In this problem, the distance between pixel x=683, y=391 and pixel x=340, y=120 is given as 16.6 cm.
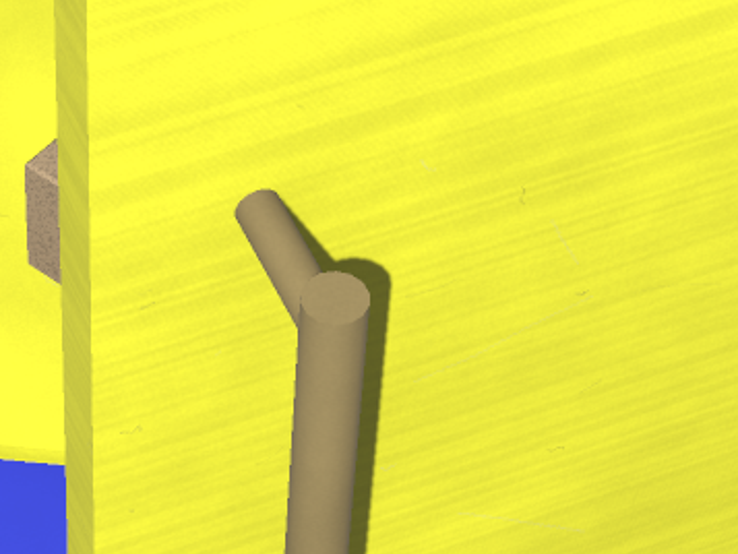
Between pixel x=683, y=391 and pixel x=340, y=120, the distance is 16.6 cm.
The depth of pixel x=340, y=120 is 67.8 cm.
